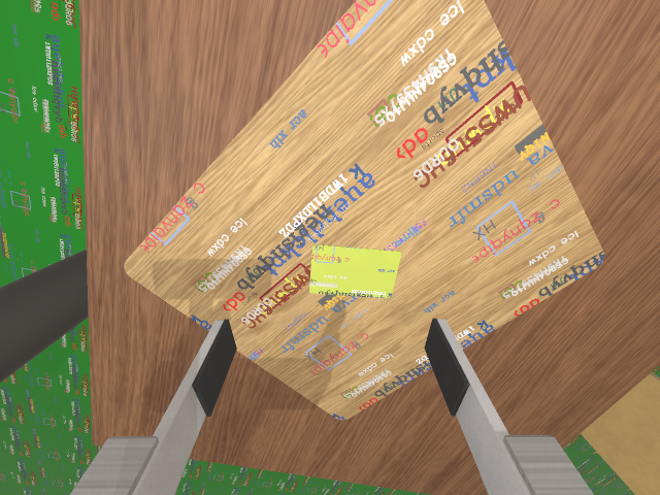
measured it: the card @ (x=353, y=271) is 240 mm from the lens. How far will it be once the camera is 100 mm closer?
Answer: 140 mm
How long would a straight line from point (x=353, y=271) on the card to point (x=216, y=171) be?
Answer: ~150 mm
